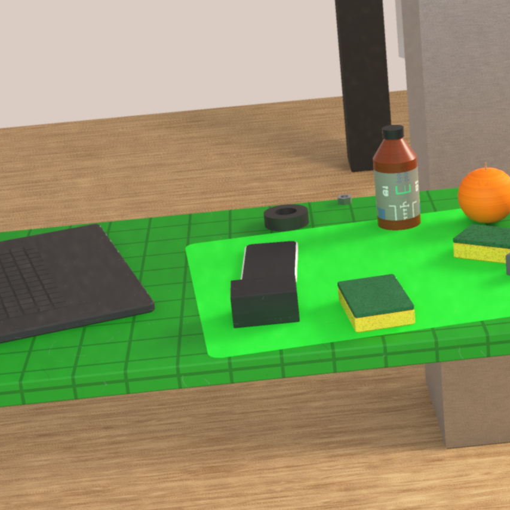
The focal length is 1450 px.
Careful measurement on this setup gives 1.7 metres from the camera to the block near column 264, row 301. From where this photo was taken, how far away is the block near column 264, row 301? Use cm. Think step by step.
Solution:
Depth = 170.0 cm (given)
Answer: 170.0 cm
